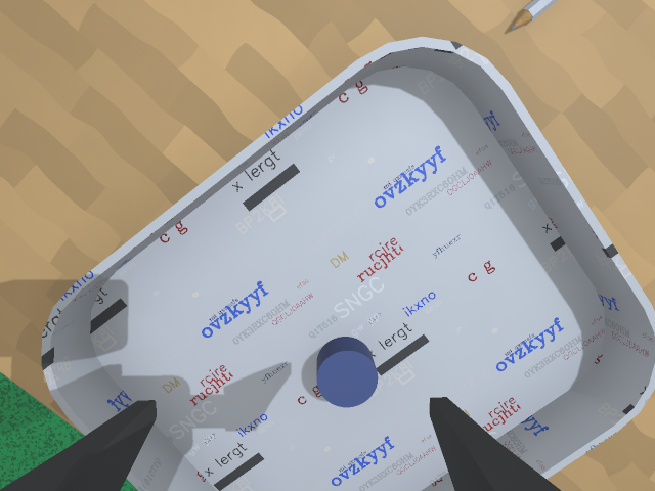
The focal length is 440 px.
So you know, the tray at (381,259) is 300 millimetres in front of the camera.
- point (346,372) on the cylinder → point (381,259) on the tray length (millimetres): 78
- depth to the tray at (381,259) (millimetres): 300
